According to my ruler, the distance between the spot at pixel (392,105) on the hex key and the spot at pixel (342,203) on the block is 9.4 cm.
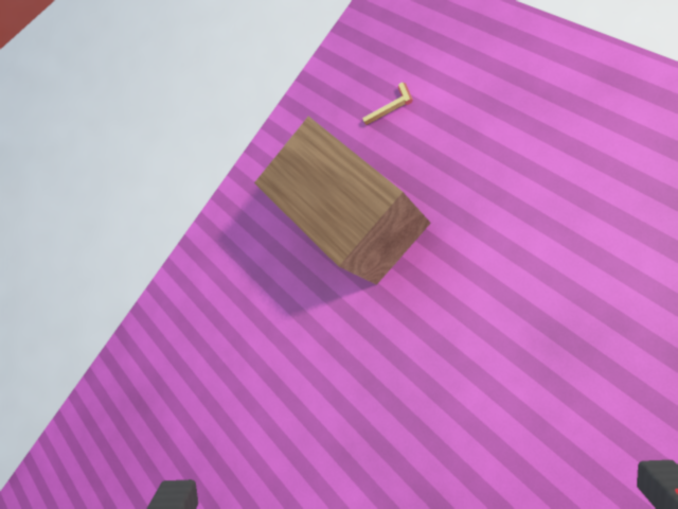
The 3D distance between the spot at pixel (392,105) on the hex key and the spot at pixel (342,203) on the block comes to 9.4 cm.
